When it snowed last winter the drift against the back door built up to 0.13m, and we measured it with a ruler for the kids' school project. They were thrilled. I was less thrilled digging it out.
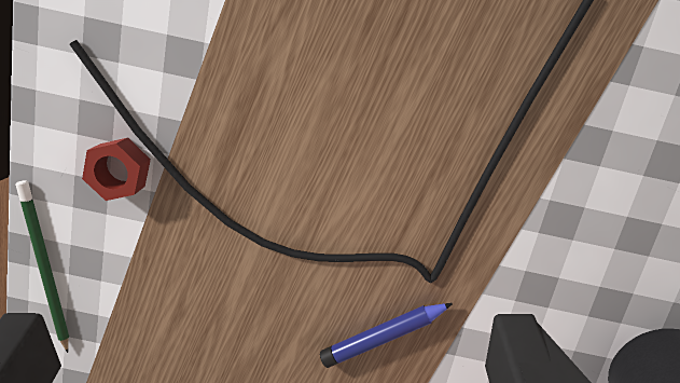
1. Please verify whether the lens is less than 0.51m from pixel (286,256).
yes
